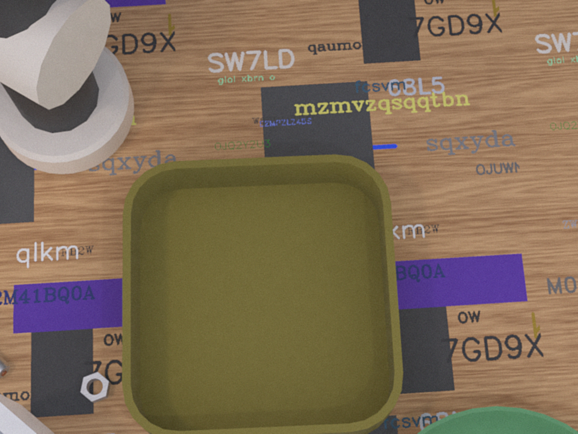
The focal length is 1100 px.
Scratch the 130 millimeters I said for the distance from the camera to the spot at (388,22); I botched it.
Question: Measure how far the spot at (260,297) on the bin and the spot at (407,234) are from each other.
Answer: 126 millimeters

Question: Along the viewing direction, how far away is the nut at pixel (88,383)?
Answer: 831 millimeters

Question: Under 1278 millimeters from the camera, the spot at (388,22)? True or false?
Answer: True

